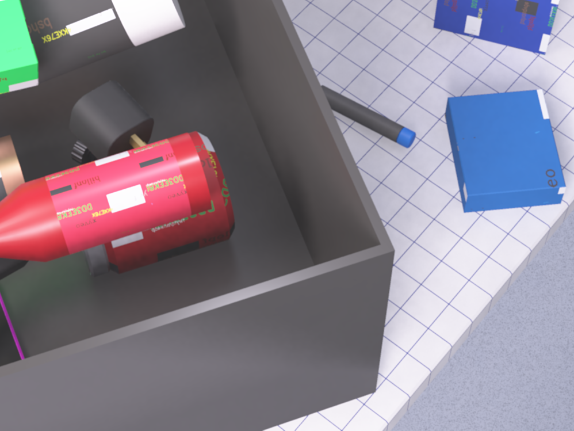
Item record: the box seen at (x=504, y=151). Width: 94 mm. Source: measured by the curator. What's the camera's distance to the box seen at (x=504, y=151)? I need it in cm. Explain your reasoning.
Physical size = 9.4 cm (from the question)
Endpoints: (453, 155), (555, 145)
Apparent size = √((555 - 453)² + (155 - 145)²) = 102 px
Focal length ≈ 1440 px
Depth = focal length · physical size / apparent size = 1440 · 9.4 / 102 = 132.7 cm
